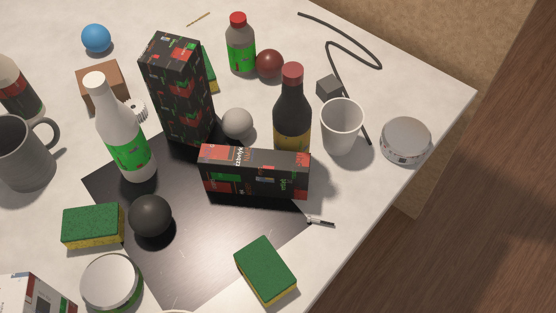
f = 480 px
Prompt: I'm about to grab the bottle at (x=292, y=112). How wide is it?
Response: Around 5.4 centimeters across.

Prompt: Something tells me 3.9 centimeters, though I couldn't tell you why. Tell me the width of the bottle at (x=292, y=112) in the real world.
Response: Close to 5.4 centimeters.

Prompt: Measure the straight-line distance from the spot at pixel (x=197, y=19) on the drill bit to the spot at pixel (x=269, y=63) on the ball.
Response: About 23.9 centimeters.

